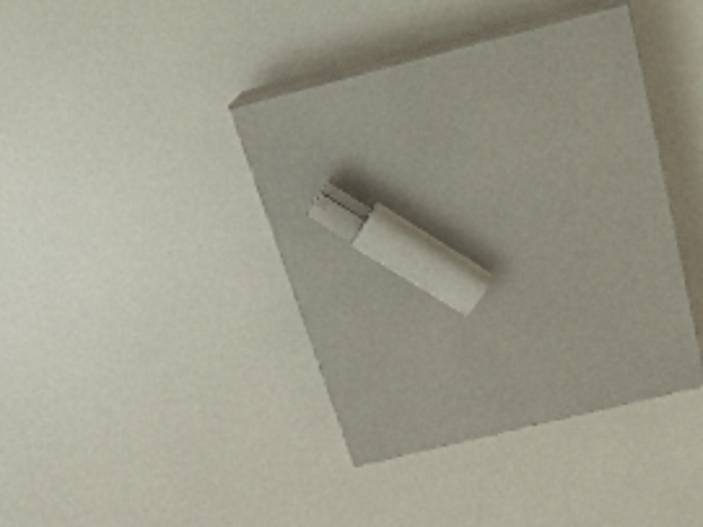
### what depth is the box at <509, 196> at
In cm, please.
Approx. 36 centimetres.

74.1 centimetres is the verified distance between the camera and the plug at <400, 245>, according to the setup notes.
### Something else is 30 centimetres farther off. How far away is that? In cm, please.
104.1 centimetres.

